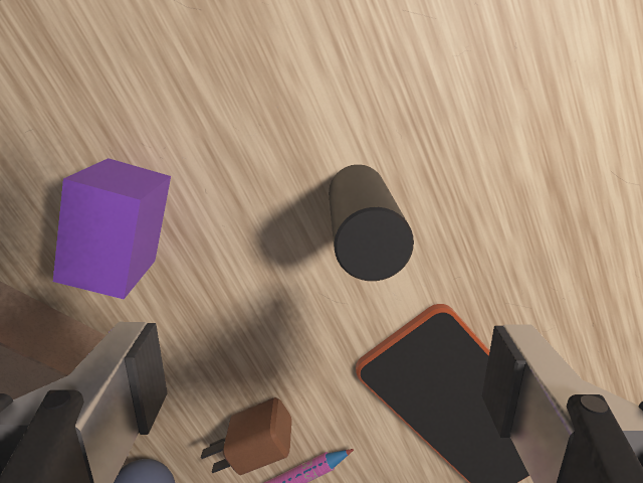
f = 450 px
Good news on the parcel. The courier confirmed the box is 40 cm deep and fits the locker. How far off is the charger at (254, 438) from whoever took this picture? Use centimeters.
25.9 cm
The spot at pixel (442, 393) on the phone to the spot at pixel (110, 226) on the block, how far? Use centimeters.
20.9 cm
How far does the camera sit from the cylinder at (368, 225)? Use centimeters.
16.5 cm
